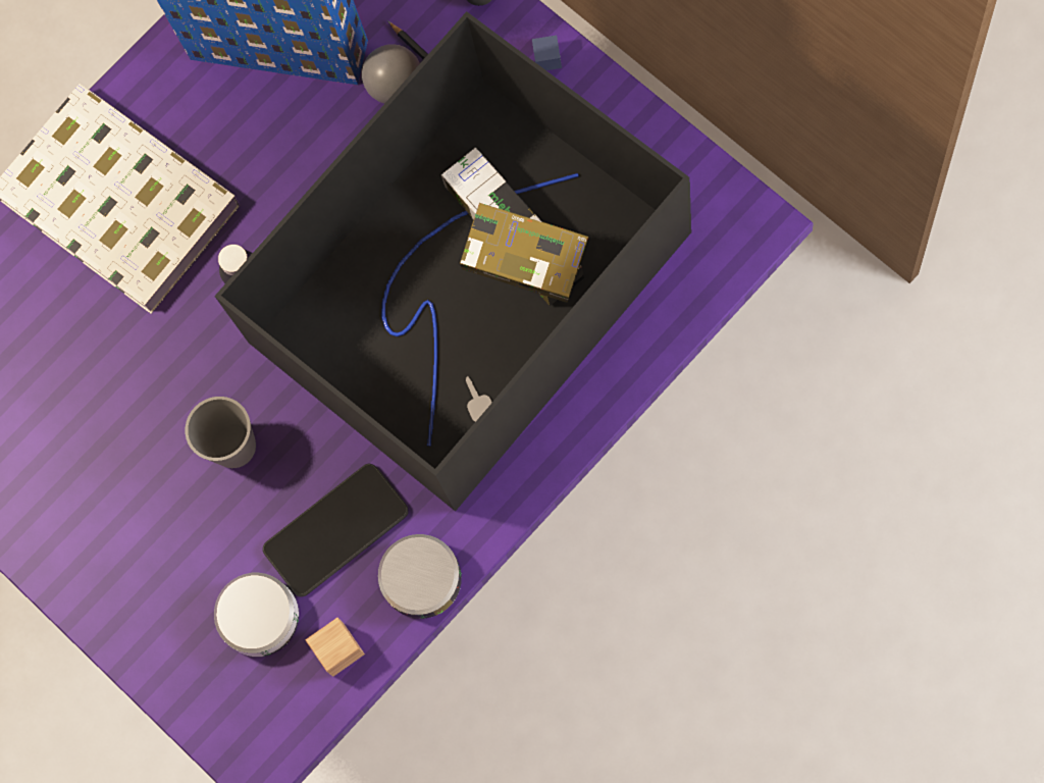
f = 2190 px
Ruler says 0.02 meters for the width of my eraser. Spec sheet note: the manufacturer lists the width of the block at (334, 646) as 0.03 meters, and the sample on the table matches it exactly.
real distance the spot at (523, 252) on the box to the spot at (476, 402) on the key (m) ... 0.14
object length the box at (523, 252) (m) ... 0.09
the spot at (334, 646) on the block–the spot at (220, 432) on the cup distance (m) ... 0.2
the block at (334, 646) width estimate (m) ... 0.03
